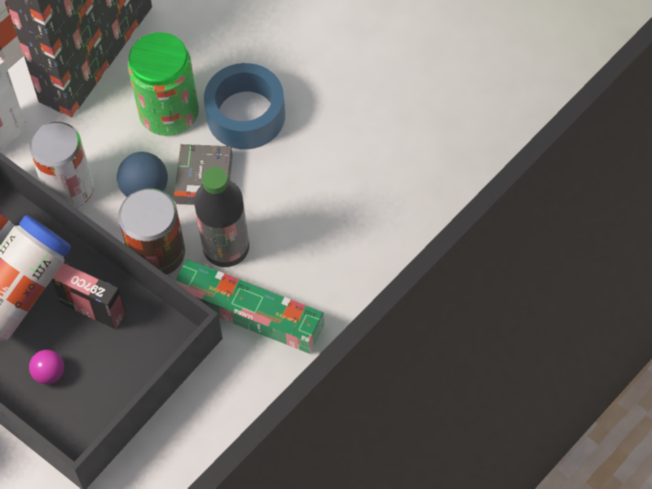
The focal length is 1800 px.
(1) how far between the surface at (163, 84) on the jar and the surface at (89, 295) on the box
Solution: Around 0.29 metres.
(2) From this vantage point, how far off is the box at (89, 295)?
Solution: The camera is 2.23 metres from the box at (89, 295).
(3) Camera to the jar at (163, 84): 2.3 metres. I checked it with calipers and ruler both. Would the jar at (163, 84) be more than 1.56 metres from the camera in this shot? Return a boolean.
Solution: true
